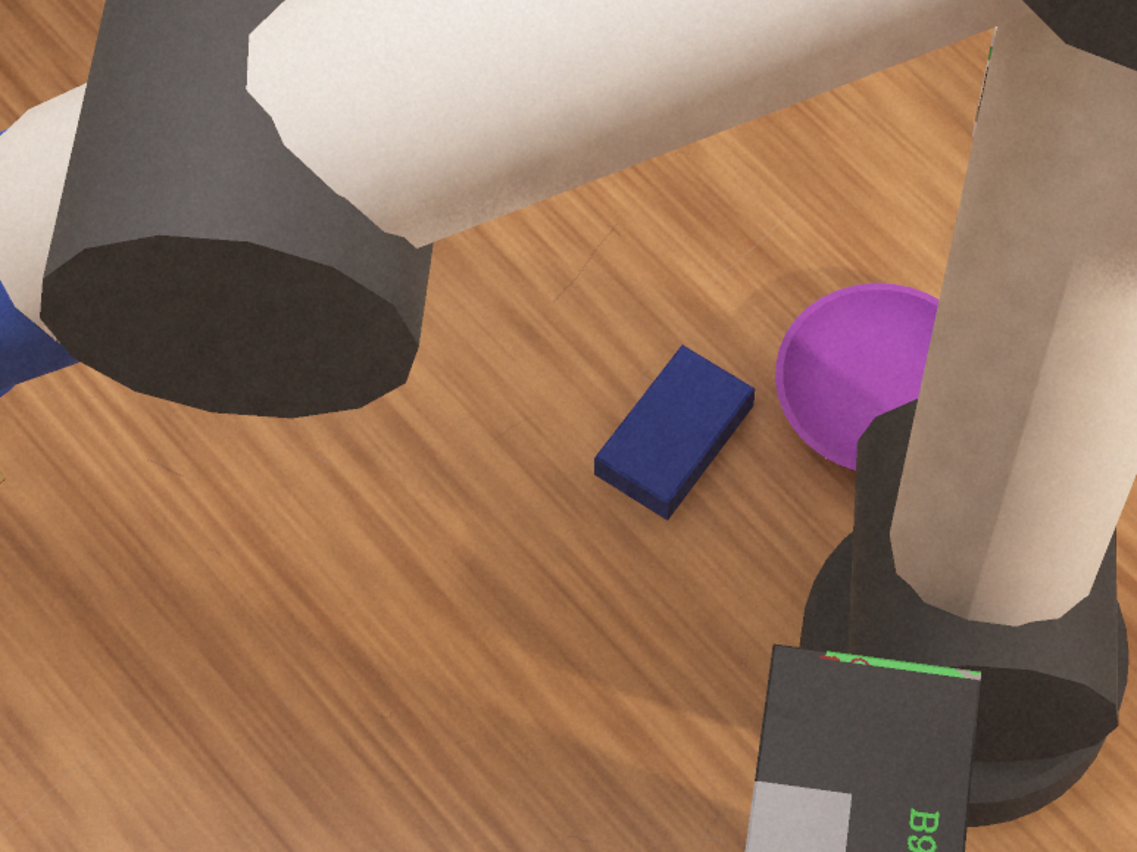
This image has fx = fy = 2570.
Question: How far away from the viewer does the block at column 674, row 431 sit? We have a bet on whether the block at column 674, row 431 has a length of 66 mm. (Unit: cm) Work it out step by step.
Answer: Actual size ≈ 6.3 cm
Edge pixels: (626, 495), (722, 367)
Size in pixels = √((722 - 626)² + (495 - 367)²) = 160 px
Depth = focal length × actual size / size in pixels = 2570 × 6.3 / 160 = 101.2 cm
